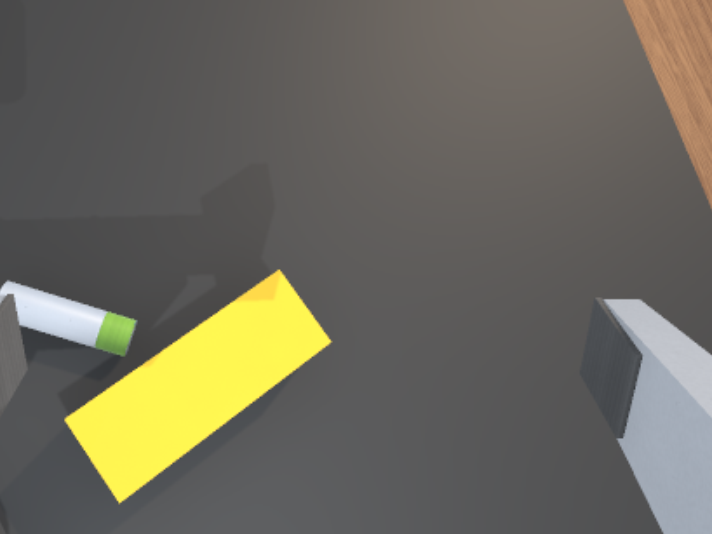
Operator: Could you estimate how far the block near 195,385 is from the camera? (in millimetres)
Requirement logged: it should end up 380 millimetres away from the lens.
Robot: Around 327 millimetres.
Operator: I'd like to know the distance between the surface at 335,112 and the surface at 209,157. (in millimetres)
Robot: About 80 millimetres, straight-line.
